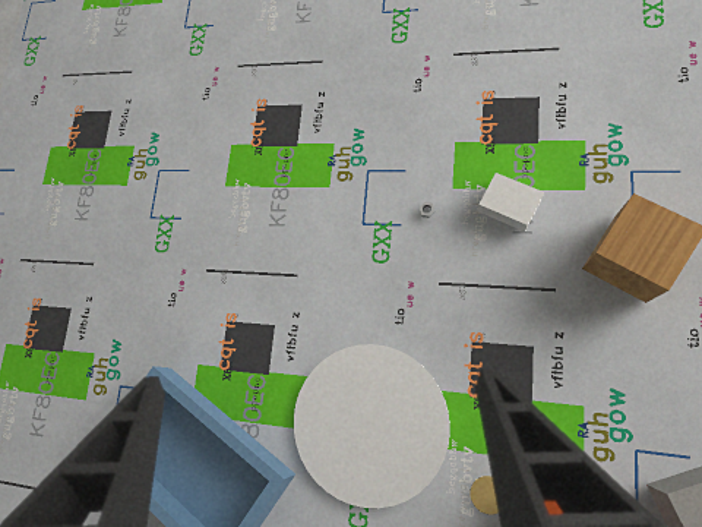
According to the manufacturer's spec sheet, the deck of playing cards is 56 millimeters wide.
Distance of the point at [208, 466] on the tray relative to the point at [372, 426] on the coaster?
Roughly 118 millimeters
